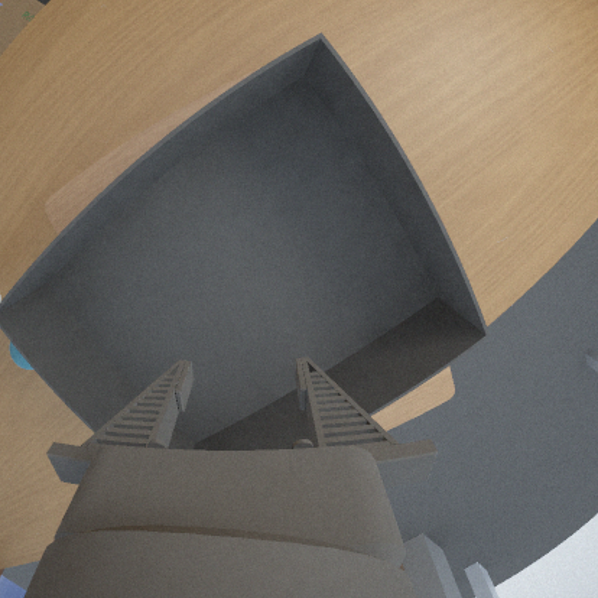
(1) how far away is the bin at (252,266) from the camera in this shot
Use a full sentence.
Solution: Relative to the camera, the bin at (252,266) sits at a depth of 28.6 centimetres.
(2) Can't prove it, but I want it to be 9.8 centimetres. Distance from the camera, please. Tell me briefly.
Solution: The bin at (252,266) is at a depth of 28.6 centimetres.
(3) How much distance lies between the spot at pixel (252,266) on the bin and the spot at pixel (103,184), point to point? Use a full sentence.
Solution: Between the spot at pixel (252,266) on the bin and the spot at pixel (103,184), the distance is 14.7 centimetres.
